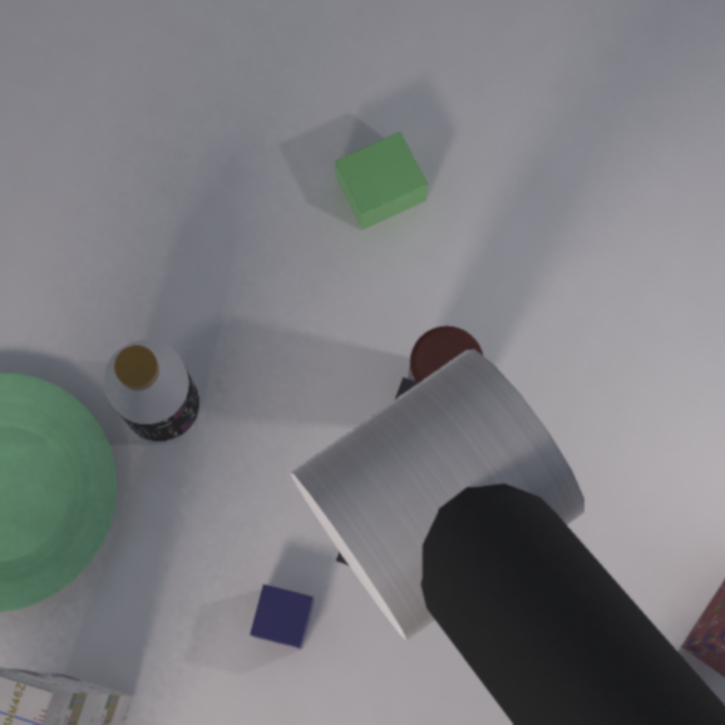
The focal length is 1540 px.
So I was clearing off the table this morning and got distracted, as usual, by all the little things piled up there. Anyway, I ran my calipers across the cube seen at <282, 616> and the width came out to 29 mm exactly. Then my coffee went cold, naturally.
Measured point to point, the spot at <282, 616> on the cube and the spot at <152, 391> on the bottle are 143 mm apart.
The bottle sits 787 mm from the camera.
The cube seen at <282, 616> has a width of 29 mm.
